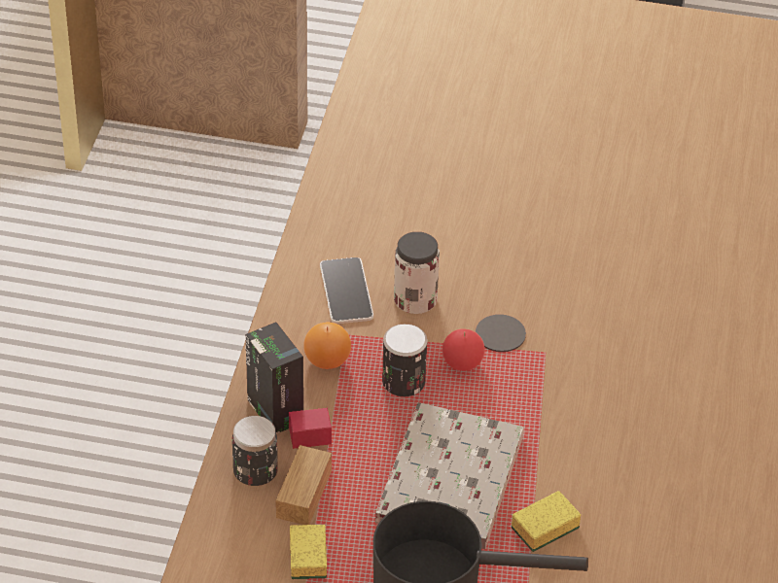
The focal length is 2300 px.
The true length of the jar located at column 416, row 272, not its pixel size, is 15 cm.
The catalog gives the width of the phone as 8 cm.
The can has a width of 7 cm.
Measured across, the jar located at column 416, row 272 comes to 8 cm.
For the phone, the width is 8 cm.
